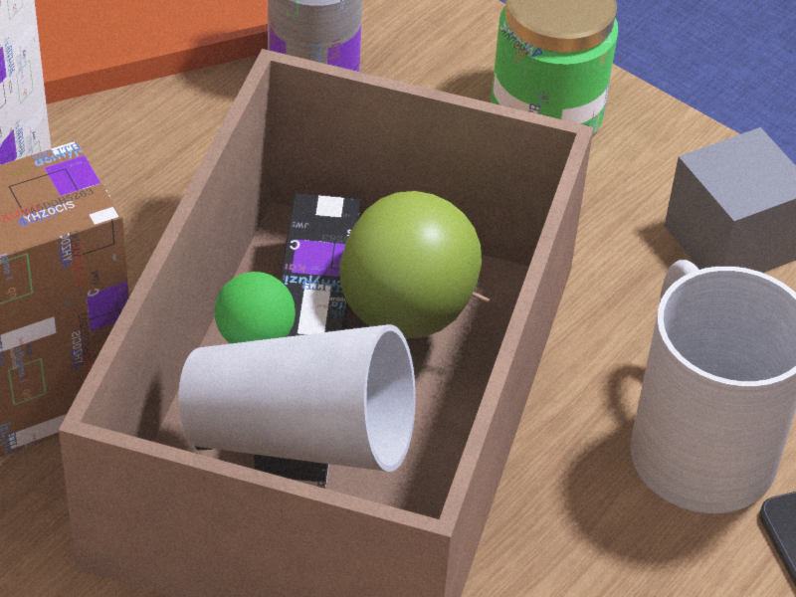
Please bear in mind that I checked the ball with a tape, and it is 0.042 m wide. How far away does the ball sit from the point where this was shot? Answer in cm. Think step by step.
Physical span ~ 4.2 cm, as given
Endpoints: (214, 311), (293, 301)
Span in the image = sqrt((293 - 214)**2 + (311 - 301)**2) = 80 px
Focal length ~ 2030 px
Depth = focal length * physical span / span in the image = 2030 * 4.2 / 80 = 106.6 cm
